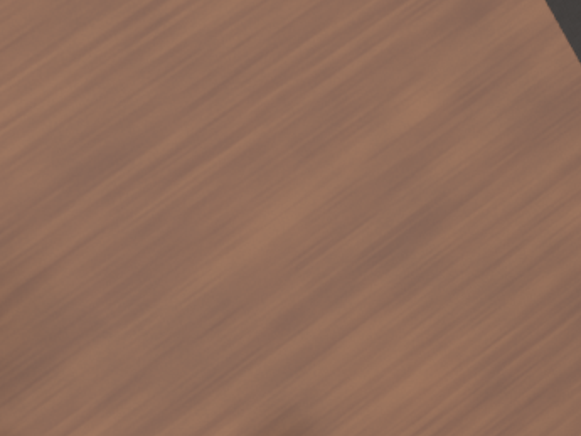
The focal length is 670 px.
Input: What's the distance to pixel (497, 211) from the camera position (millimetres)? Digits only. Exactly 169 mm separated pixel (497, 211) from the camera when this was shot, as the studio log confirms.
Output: 169
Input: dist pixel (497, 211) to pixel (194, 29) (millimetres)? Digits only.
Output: 84
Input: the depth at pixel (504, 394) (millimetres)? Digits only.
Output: 169
